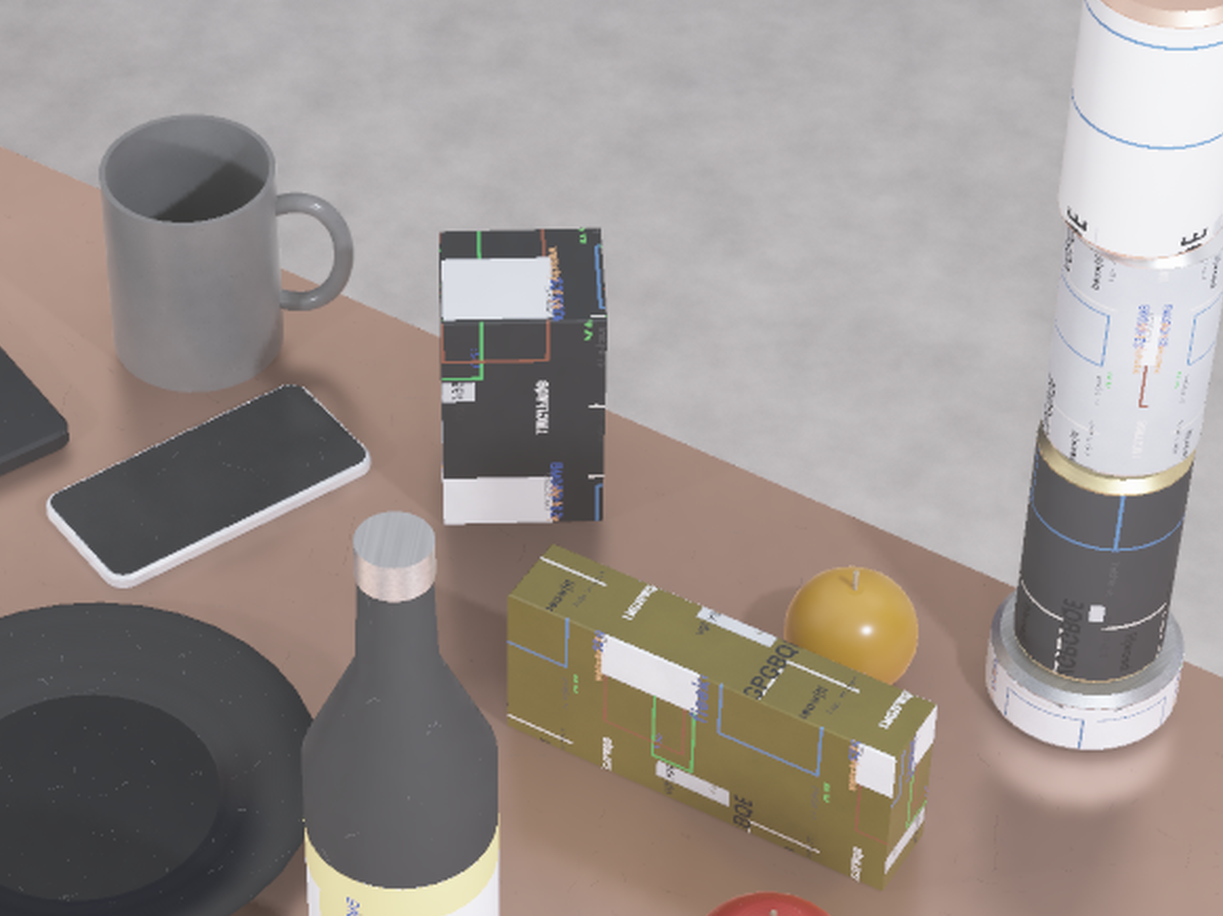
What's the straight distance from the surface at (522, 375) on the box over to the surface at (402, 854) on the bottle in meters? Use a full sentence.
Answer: The direct distance between the surface at (522, 375) on the box and the surface at (402, 854) on the bottle works out to 0.37 m.
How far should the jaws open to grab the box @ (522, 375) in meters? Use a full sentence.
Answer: The true width of the box @ (522, 375) is 0.07 m.
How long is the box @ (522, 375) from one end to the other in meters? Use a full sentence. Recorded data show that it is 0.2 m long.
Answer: The overall length of the box @ (522, 375) works out to 0.2 m.
